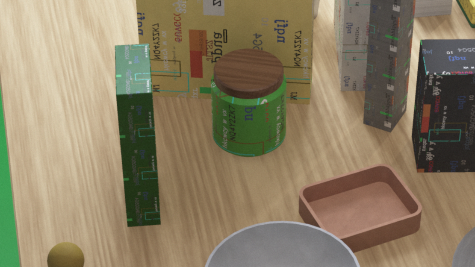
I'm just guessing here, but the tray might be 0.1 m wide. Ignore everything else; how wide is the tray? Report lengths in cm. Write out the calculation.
Distance ≈ 149.3 cm
Endpoints: (311, 224), (413, 194)
Size in the image = √((413 − 311)² + (224 − 194)²) = 106 px
Focal length ≈ 1330 px
True size = distance × size in the image / focal length = 149.3 × 106 / 1330 = 11.9 cm
